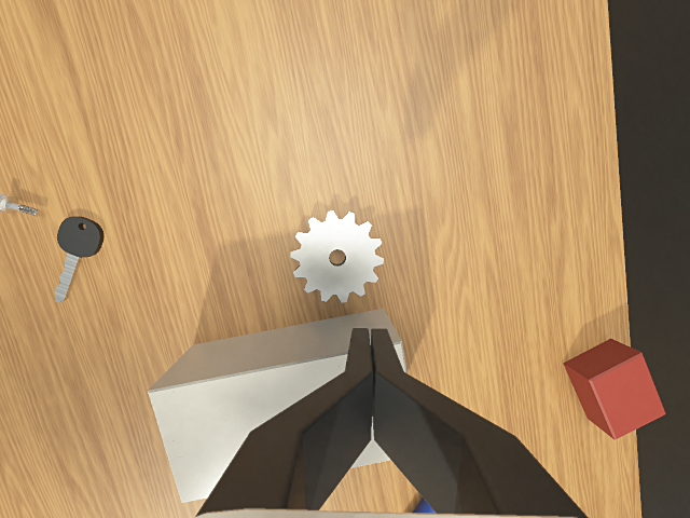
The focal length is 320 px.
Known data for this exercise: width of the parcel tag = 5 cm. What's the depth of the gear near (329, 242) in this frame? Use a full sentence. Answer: Relative to the camera, the gear near (329, 242) sits at a depth of 18 cm.
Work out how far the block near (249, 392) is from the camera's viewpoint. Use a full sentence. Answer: The block near (249, 392) sits 15 cm from the camera.
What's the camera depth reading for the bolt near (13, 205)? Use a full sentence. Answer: The camera depth at the bolt near (13, 205) is 17 cm.
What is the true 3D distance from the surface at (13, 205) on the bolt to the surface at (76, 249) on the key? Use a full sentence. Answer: The vector from the surface at (13, 205) on the bolt to the surface at (76, 249) on the key has a length of 4 cm.
